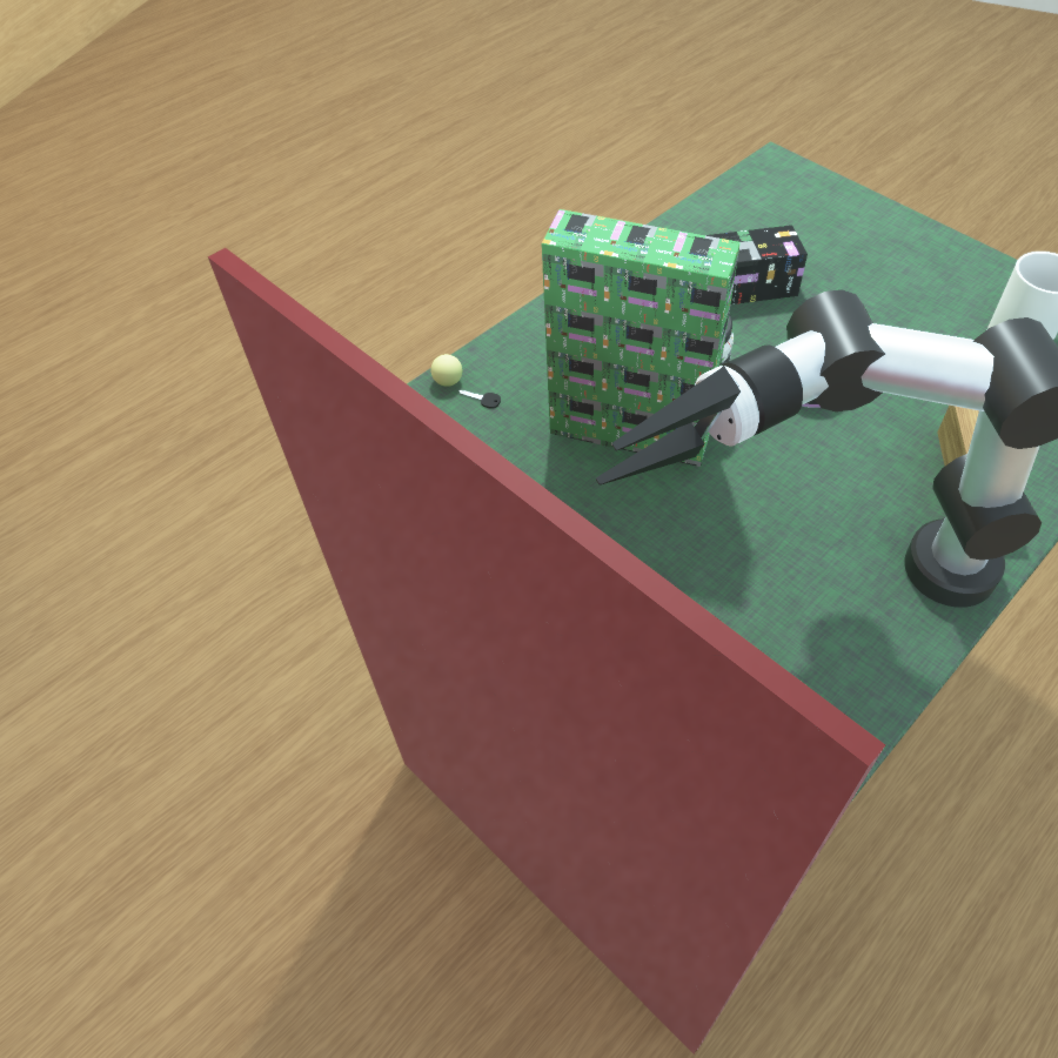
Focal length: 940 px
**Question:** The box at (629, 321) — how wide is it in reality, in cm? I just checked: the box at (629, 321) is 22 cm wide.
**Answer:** 22 cm

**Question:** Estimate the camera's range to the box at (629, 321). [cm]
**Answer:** about 112.1 cm

